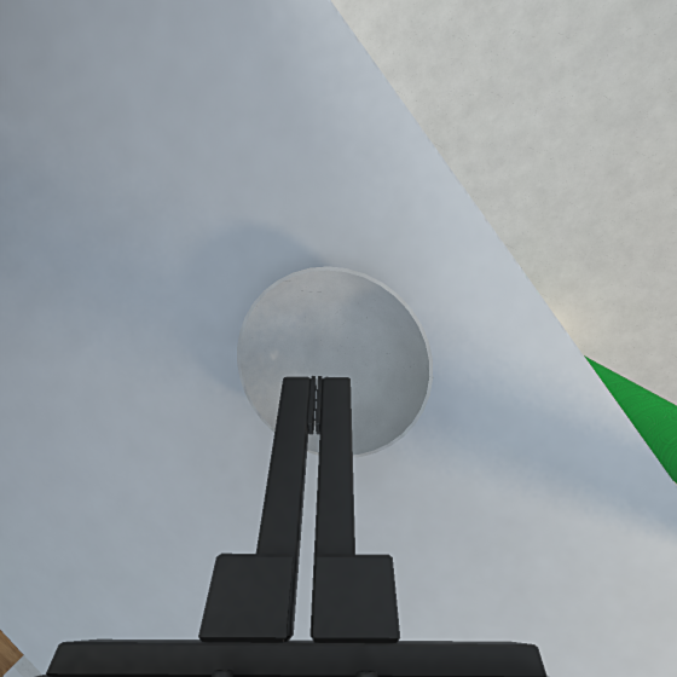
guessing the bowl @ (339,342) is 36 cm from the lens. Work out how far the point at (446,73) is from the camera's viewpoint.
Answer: 97.9 cm
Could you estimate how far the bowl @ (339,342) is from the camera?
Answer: 31 cm
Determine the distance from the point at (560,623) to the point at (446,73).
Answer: 133.6 cm
